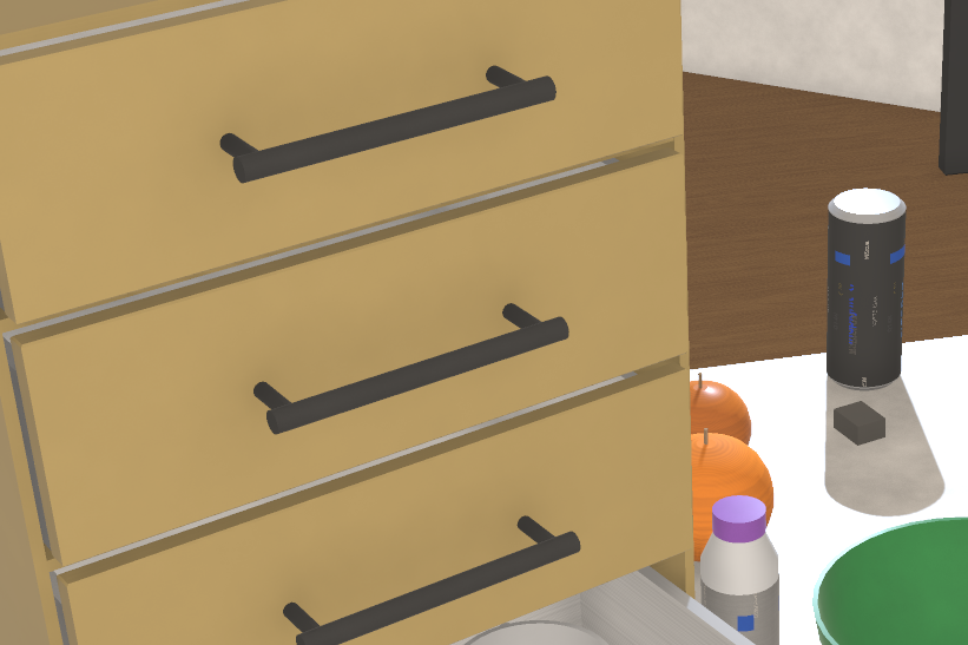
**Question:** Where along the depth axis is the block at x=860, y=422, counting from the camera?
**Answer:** 5.1 feet

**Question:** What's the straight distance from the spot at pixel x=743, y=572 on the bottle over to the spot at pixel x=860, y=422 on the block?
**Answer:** 1 foot

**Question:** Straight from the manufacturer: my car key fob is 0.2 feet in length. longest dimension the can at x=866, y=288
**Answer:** 0.5 feet

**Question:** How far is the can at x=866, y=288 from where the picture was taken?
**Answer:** 5.2 feet

